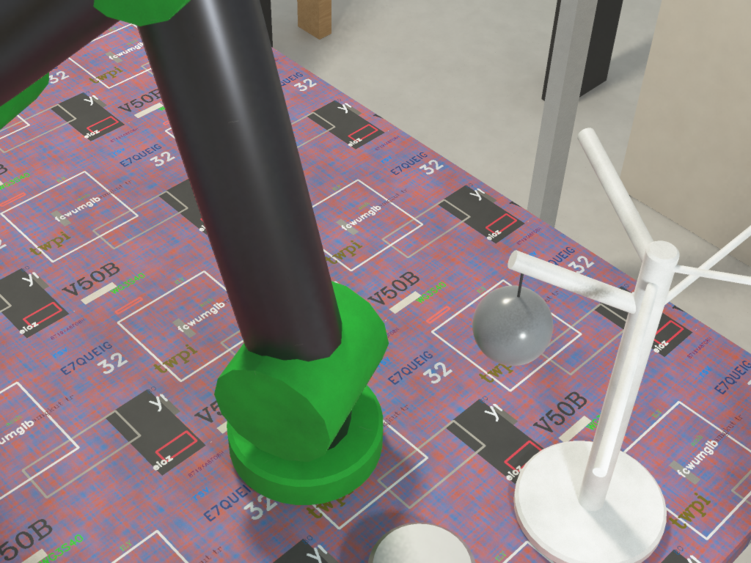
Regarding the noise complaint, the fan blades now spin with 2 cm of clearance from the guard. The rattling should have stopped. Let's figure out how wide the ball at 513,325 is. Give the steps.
Distance from the camera ~ 76.1 cm
Edges: (484, 353), (541, 297)
Apparent span = sqrt((541 - 484)**2 + (353 - 297)**2) = 80 px
Focal length ~ 1100 px
True span = distance from the camera * apparent span / focal length = 76.1 * 80 / 1100 = 5.5 cm
